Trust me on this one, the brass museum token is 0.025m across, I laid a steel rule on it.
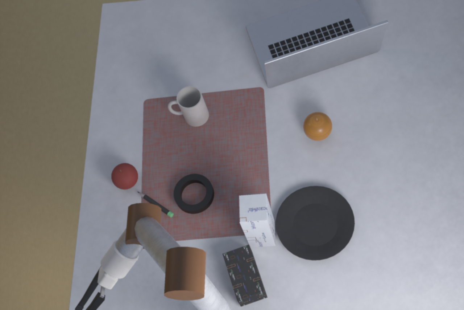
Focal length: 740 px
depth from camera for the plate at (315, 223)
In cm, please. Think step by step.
Physical size ≈ 21.2 cm
Edges: (276, 223), (354, 223)
Size in the image = 354 - 276 = 78 px
Distance from the camera = focal length · physical size / size in the image = 740 · 21.2 / 78 = 201.1 cm
